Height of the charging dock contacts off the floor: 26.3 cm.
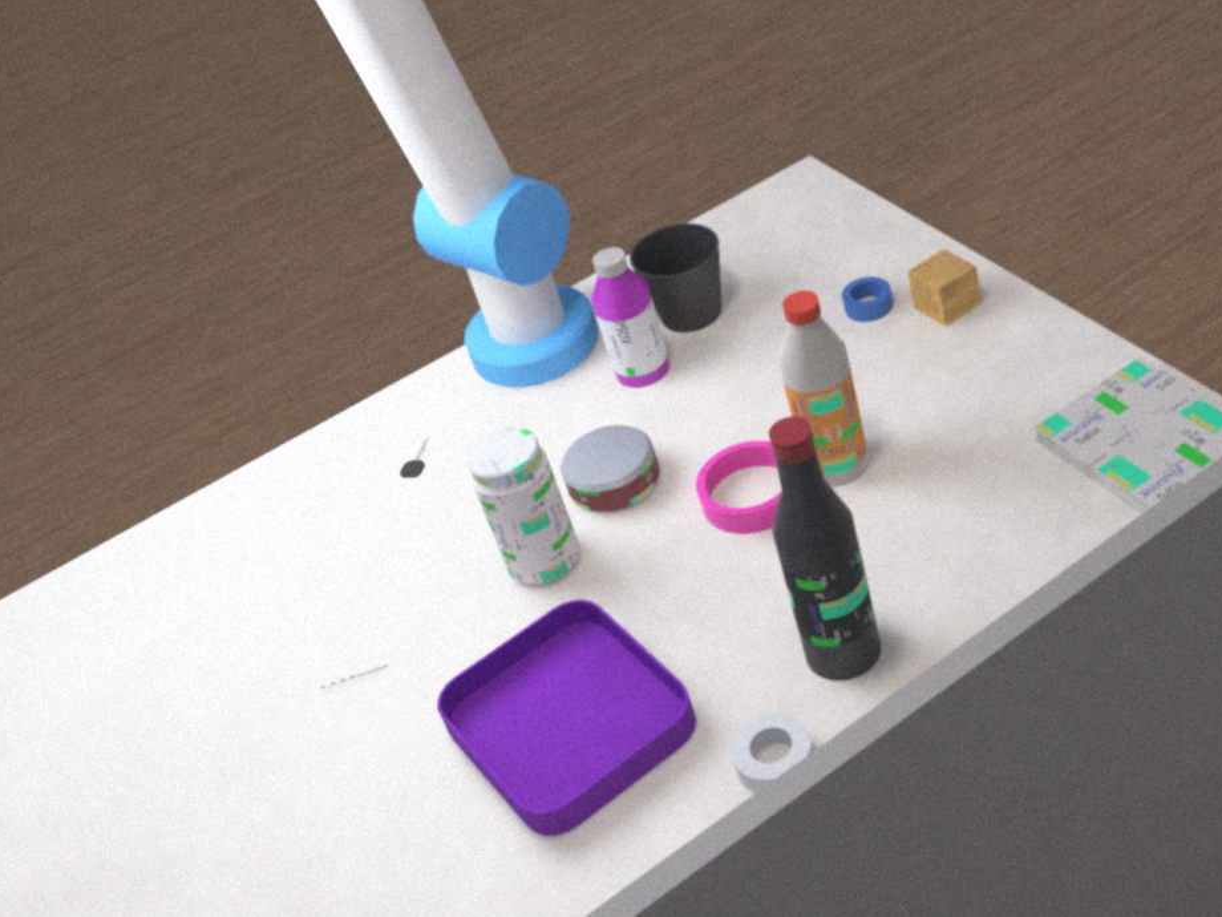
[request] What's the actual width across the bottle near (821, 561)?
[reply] approx. 5.8 cm
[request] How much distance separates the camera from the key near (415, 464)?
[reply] approx. 154.7 cm
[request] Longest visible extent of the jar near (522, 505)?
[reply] approx. 13.8 cm
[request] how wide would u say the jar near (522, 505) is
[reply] approx. 6.3 cm
